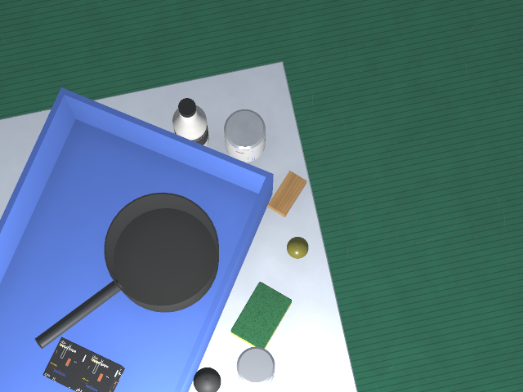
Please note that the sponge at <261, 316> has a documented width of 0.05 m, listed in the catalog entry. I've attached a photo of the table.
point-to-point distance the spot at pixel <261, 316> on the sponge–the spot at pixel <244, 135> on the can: 0.24 m.
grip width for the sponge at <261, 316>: 0.05 m.
